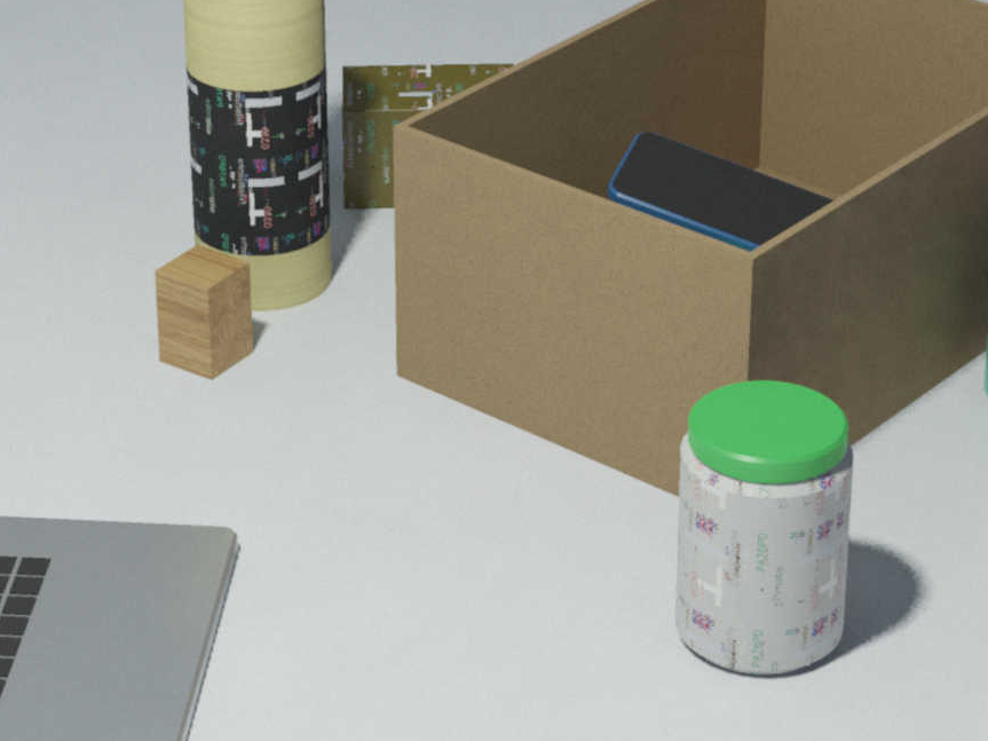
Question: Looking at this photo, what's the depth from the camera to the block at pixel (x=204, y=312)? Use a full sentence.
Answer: The z-distance from the camera to the block at pixel (x=204, y=312) is 6.3 ft.

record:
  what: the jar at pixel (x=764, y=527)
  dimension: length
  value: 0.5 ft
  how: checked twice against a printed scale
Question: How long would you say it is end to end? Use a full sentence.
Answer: The longest visible dimension of the jar at pixel (x=764, y=527) is 0.5 ft.

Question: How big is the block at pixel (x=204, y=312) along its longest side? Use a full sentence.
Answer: Along its longest axis, the block at pixel (x=204, y=312) measures 0.3 ft.

